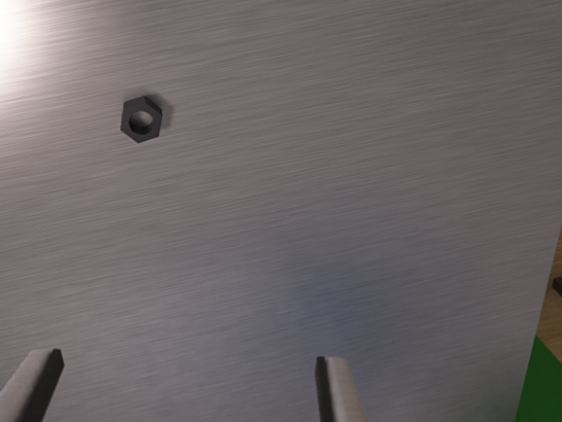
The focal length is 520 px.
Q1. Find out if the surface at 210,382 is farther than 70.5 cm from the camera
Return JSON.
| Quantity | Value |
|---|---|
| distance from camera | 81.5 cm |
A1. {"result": true}

